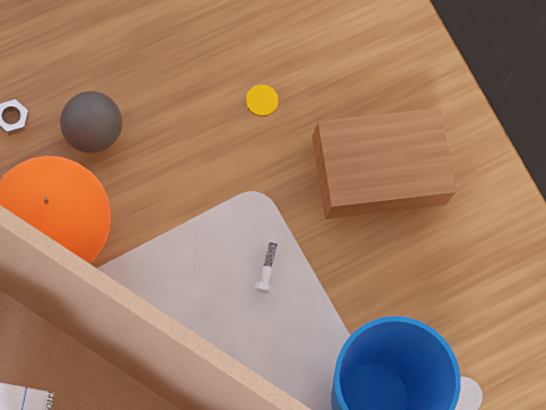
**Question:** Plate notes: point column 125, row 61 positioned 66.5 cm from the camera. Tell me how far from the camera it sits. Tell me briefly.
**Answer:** The camera is 66.5 cm from point column 125, row 61.

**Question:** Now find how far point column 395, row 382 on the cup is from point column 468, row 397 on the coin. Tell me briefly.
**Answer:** I get 3.5 cm.

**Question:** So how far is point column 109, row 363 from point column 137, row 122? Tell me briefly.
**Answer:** Straight line: 11.5 cm.

